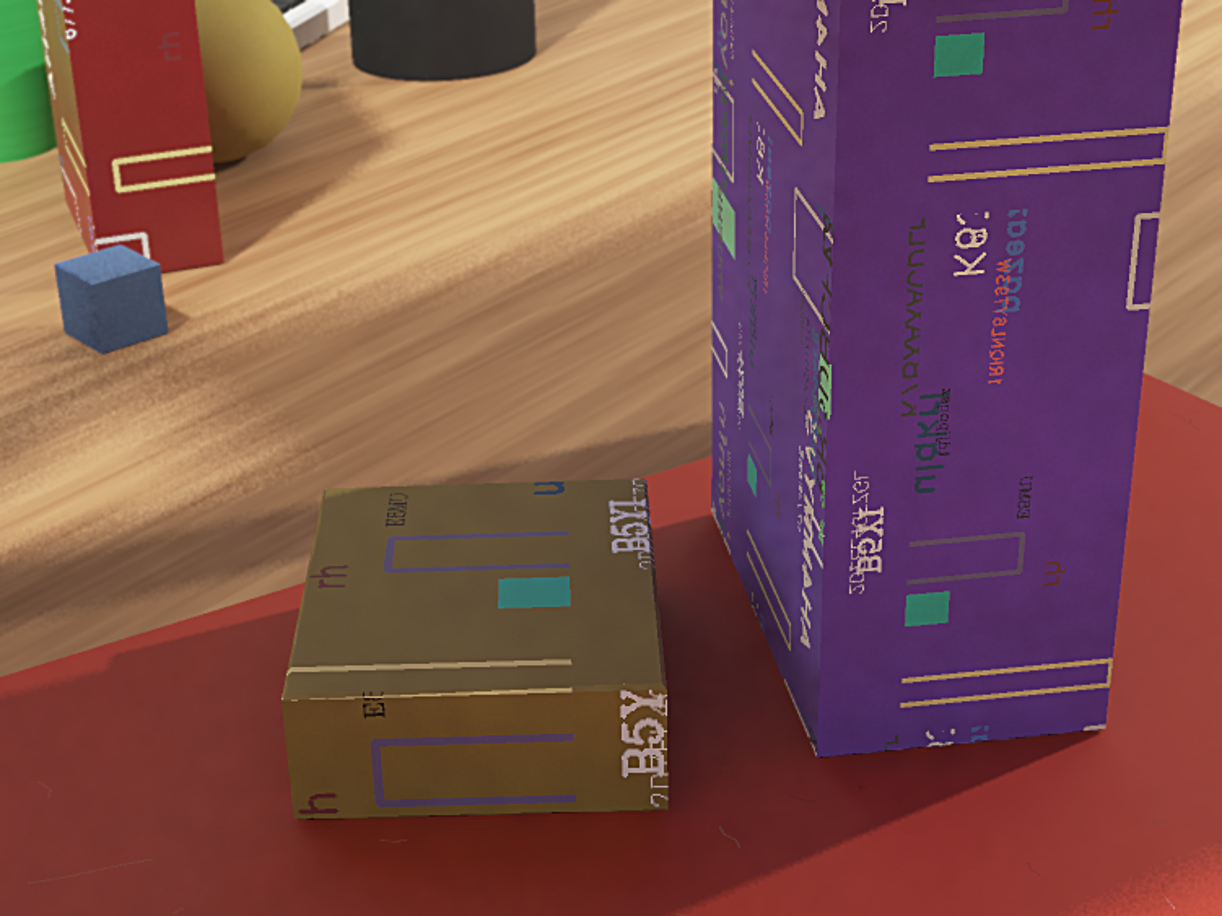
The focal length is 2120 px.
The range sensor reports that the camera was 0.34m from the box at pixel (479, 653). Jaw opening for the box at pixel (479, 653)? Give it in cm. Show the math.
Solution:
Distance = 34.0 cm, as given
Opposite edges: (292, 654), (661, 644)
Apparent span = sqrt((661 - 292)^2 + (654 - 644)^2) = 369 px
True span = distance * apparent span / focal length = 34.0 * 369 / 2120 = 5.9 cm
